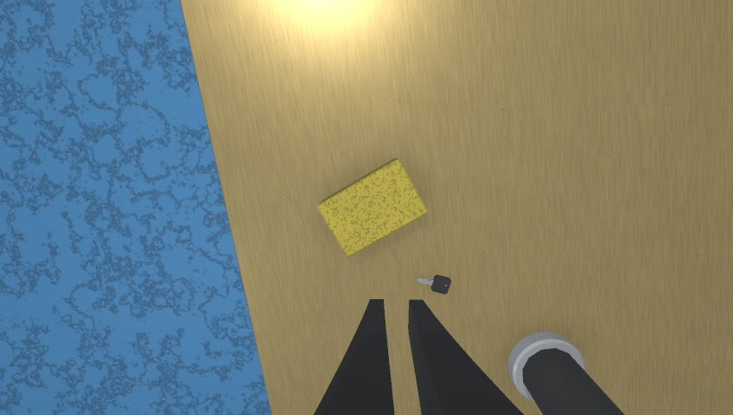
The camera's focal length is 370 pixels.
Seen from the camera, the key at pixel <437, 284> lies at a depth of 18 inches.
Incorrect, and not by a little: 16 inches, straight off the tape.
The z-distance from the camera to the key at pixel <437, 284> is 16 inches.
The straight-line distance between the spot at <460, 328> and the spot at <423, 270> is 3.2 inches.
